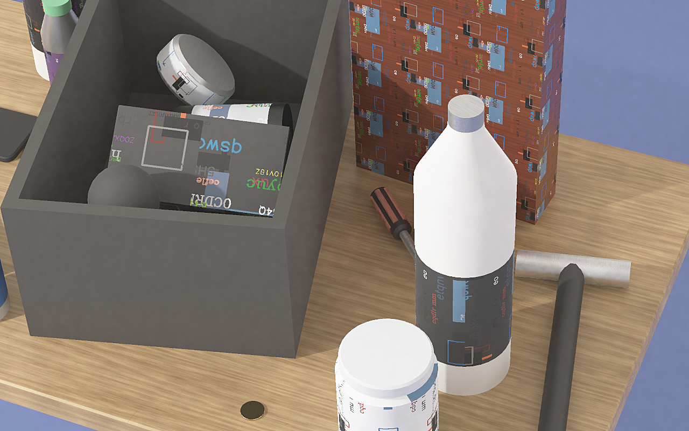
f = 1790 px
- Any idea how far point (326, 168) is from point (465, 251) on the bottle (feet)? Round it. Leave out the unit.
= 1
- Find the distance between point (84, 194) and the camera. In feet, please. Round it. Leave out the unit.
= 6
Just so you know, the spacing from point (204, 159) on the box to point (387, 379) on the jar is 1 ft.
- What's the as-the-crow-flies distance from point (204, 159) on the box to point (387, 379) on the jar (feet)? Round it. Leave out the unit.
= 1
